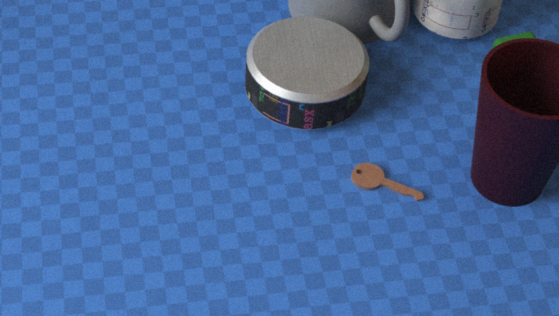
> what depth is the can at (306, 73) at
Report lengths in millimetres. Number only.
760
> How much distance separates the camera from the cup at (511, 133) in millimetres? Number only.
678
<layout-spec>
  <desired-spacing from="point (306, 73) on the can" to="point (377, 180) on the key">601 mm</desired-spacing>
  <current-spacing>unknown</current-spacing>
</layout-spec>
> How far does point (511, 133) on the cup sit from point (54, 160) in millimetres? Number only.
296
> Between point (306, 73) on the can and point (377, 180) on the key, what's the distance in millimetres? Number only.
87
